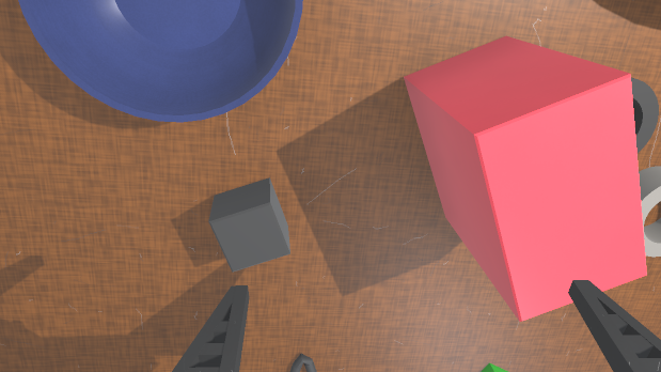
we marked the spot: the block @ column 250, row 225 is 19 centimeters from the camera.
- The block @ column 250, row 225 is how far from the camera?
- 19 centimeters
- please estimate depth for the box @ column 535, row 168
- 13.7 centimeters
